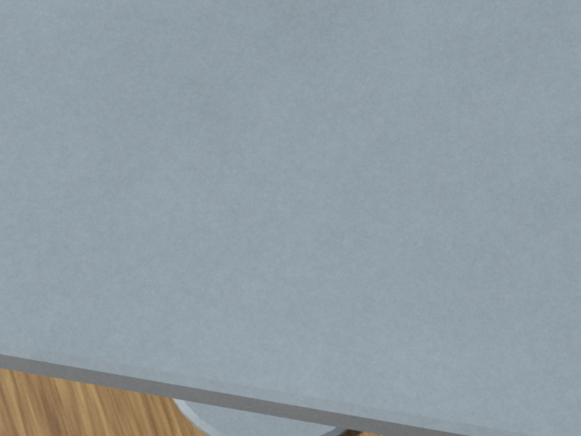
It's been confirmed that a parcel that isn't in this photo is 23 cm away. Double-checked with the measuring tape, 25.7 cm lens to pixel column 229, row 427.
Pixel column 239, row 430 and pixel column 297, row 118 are 16.7 cm apart.
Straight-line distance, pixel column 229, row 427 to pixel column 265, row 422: 0.9 cm.
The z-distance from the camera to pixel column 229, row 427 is 25.7 cm.
